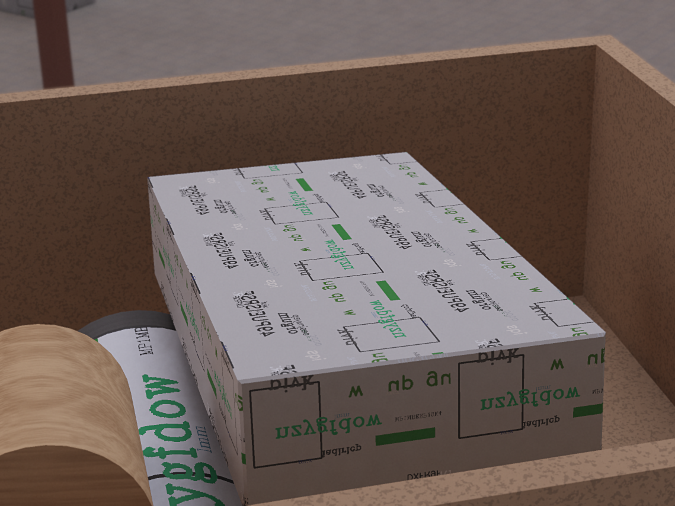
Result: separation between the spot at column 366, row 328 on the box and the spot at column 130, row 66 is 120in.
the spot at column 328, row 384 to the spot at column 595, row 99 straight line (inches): 11
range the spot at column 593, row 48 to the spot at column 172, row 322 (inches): 8.5
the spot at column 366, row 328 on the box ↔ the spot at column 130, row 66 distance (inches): 120
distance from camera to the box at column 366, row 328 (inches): 15.3
